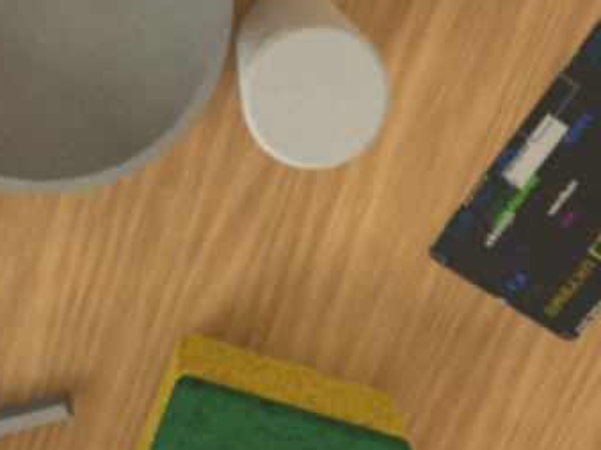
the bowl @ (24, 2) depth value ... 20.7 cm.
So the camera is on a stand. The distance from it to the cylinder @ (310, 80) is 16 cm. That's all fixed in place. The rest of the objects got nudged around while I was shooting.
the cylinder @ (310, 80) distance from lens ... 16 cm.
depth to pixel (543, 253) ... 23.8 cm.
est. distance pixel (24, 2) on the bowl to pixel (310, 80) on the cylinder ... 8 cm.
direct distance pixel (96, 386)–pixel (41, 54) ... 9.2 cm.
